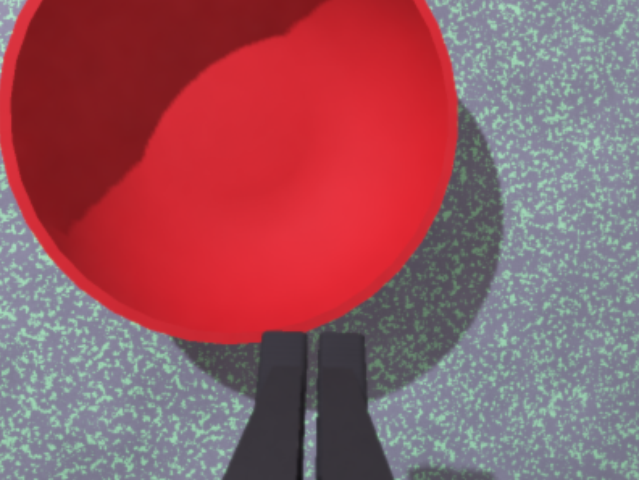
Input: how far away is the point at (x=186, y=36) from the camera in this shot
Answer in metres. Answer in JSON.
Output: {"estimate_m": 0.174}
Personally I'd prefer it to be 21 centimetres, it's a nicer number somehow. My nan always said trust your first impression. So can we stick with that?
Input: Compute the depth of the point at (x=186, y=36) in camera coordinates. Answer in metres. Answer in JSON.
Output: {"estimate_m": 0.174}
